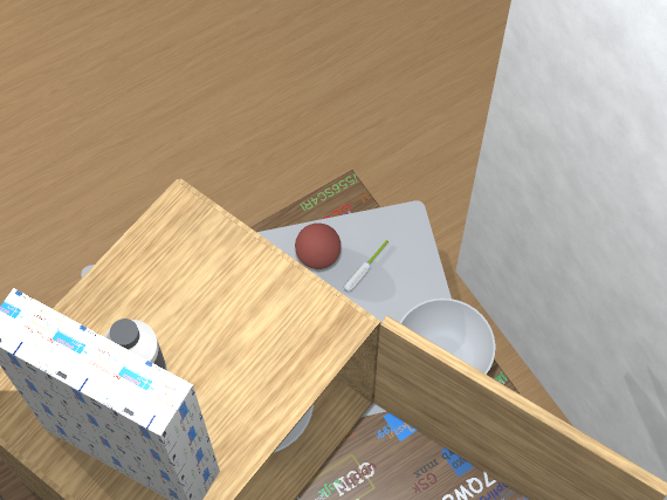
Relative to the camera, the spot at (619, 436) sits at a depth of 2235 millimeters.
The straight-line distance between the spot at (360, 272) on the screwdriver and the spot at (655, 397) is 583 millimeters.
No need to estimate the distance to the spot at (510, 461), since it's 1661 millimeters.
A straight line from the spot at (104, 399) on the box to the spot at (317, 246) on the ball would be 719 millimeters long.
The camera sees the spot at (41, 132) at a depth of 2904 millimeters.
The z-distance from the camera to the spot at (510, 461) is 1661 millimeters.
